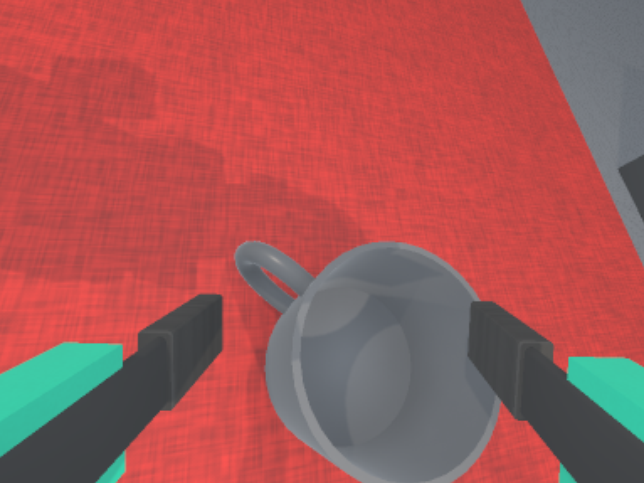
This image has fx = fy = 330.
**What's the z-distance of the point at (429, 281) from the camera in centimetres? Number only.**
16.4

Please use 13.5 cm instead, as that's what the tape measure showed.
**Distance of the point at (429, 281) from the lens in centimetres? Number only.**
13.5

